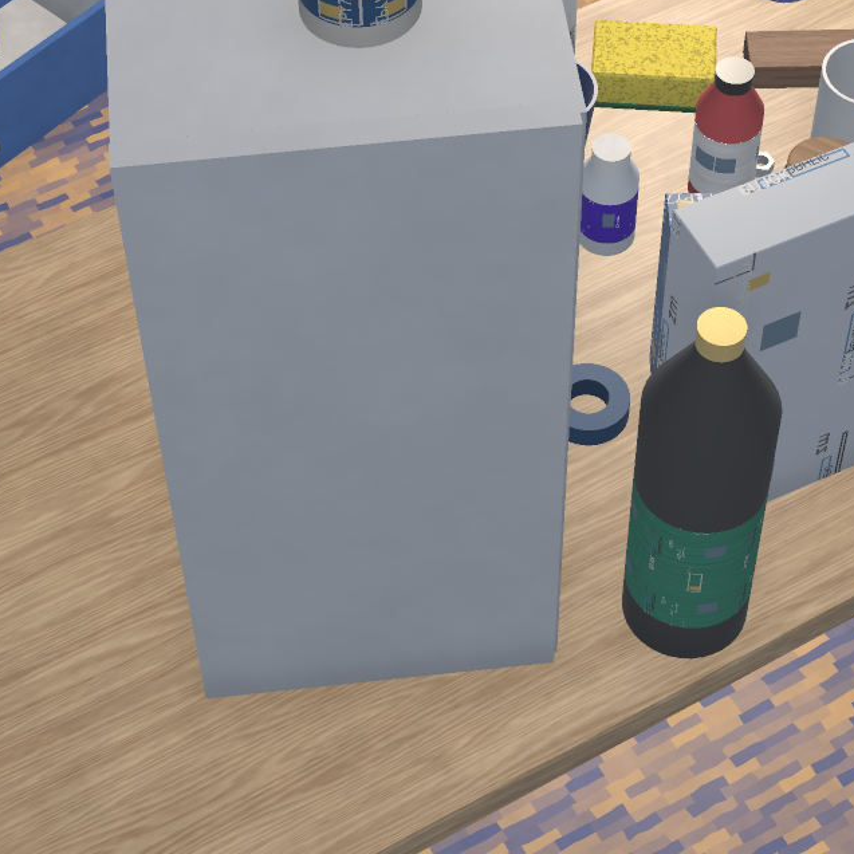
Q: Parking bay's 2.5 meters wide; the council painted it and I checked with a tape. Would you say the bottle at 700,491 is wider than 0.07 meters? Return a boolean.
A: True
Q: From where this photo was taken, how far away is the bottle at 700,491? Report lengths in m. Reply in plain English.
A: Roughly 1.41 meters from the viewpoint.
